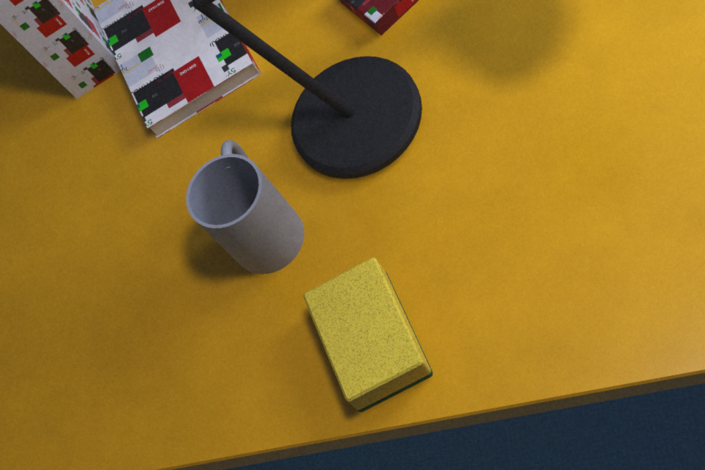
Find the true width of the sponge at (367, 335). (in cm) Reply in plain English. Edge to edge, the sponge at (367, 335) spans 7 cm.
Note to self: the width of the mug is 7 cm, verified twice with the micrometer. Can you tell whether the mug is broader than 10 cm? no
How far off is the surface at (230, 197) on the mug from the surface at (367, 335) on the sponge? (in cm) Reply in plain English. Measured point to point, the surface at (367, 335) on the sponge and the surface at (230, 197) on the mug are 20 cm apart.
